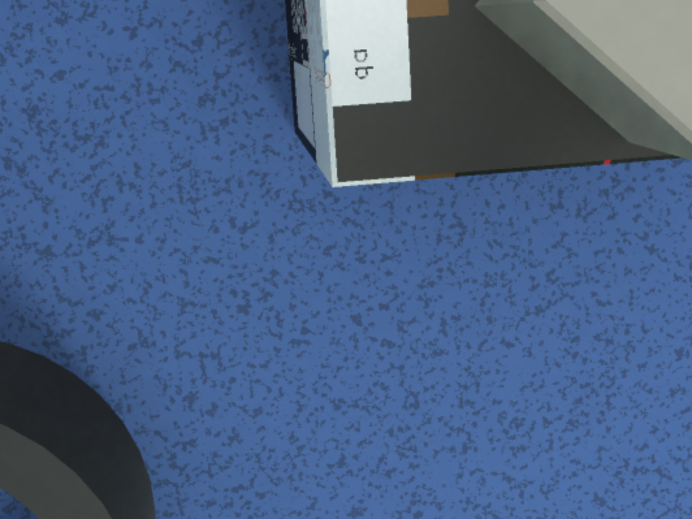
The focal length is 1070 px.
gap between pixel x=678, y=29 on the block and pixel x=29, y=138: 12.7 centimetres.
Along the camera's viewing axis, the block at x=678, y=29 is 10.6 centimetres out.
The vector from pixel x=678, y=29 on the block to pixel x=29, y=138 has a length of 12.7 centimetres.
